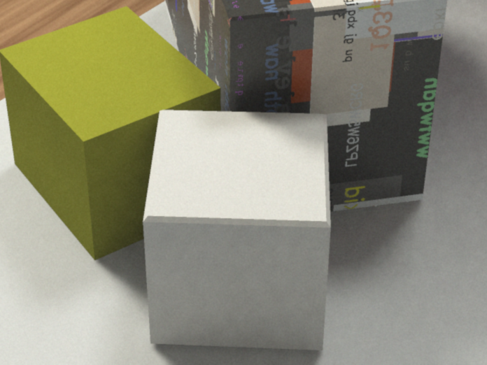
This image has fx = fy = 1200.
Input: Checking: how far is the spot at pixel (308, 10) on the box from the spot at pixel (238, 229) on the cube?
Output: 67 mm.
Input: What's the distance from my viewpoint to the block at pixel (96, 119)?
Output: 345 mm.
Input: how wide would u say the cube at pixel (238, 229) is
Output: 48 mm.
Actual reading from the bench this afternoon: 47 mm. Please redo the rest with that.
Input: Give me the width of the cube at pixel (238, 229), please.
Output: 47 mm.
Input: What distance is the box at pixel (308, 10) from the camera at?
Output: 327 mm.
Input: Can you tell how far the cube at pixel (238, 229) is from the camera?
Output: 302 mm.
